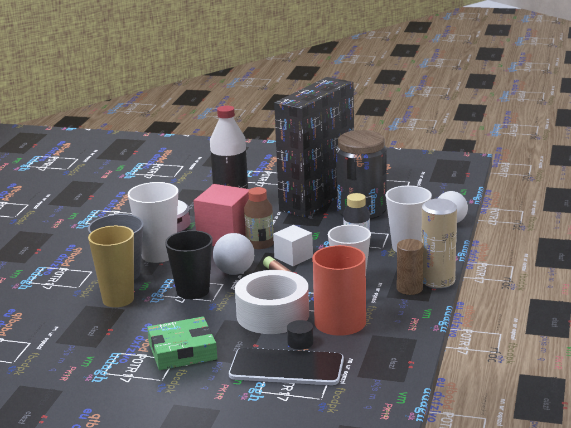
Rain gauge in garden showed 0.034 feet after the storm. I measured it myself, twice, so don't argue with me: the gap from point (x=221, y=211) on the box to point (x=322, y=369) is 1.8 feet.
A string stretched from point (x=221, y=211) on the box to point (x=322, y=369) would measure 1.8 feet.
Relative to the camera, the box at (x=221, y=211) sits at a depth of 8.1 feet.
